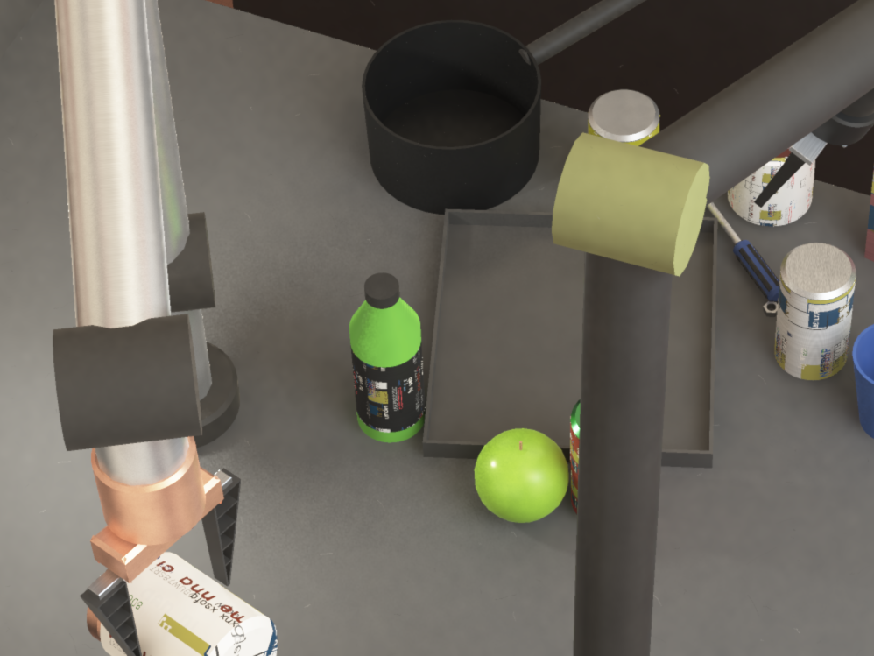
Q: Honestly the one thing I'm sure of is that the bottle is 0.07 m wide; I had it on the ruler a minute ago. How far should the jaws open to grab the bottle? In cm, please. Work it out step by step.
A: Actual size ≈ 7.0 cm (from the question)
There's nothing to calculate: the width is 7.0 cm.
